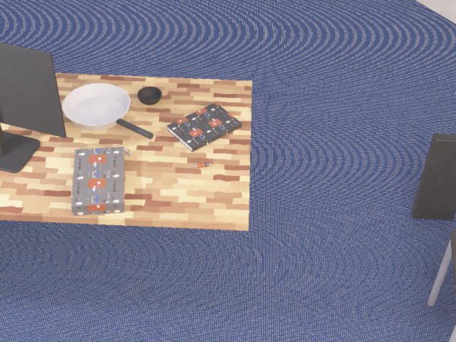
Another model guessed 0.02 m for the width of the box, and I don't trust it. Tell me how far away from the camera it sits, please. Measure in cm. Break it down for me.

Physical size ≈ 16.1 cm
Edge pixels: (73, 181), (124, 181)
Apparent size = 124 - 73 = 51 px
Focal length ≈ 720 px
Distance from the camera = focal length × physical size / apparent size = 720 × 16.1 / 51 = 227.3 cm
